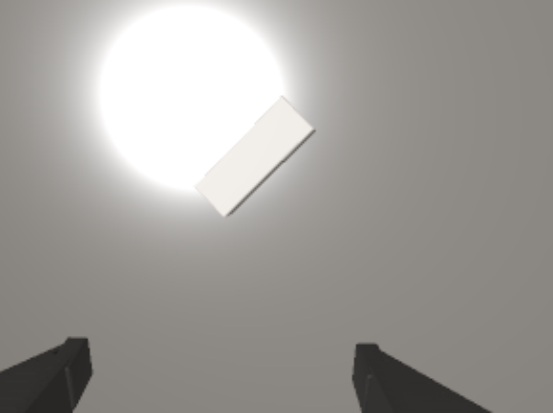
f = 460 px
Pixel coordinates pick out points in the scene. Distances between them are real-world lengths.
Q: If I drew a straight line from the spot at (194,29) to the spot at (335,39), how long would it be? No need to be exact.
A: around 8 cm
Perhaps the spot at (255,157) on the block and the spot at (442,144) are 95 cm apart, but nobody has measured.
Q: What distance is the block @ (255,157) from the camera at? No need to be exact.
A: around 25 cm
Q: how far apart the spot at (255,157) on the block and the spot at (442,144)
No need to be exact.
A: around 10 cm
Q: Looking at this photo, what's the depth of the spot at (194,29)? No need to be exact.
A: around 27 cm
